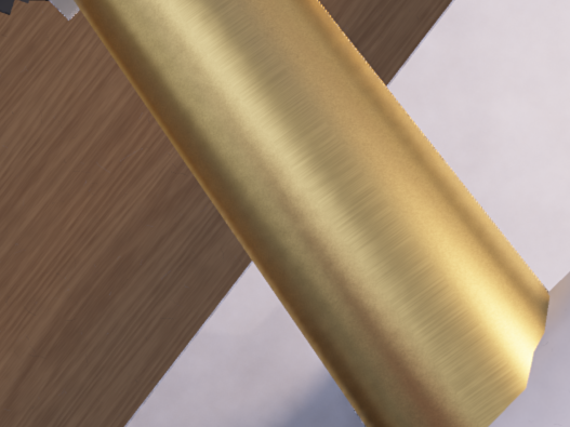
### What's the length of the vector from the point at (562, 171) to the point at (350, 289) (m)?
0.655

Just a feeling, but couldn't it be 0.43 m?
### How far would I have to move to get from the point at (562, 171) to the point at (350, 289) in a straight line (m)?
0.655

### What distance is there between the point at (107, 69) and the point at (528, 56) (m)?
0.878

